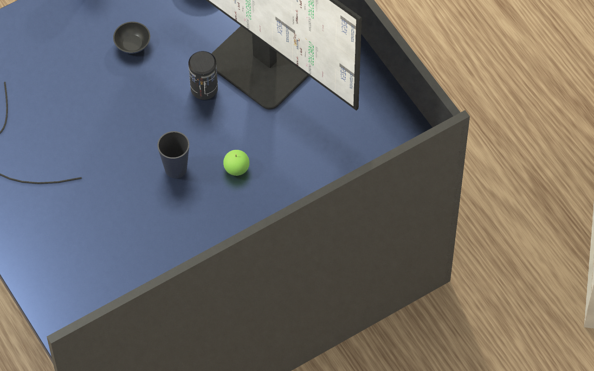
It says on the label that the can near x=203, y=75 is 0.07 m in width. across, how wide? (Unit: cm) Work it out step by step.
Actual size ≈ 7.0 cm, as given
Answer: 7.0 cm
